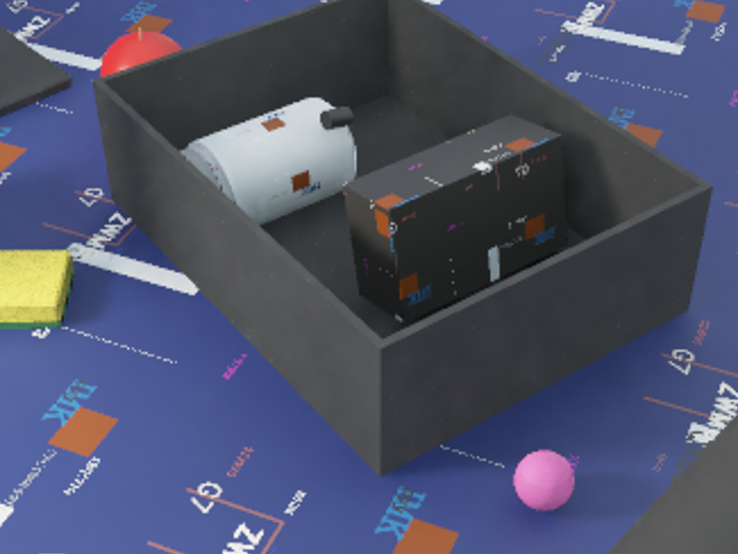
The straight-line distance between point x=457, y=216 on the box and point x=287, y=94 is 27.8 centimetres.
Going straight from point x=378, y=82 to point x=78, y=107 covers 28.8 centimetres.
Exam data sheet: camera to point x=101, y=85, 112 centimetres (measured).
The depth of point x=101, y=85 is 112 centimetres.
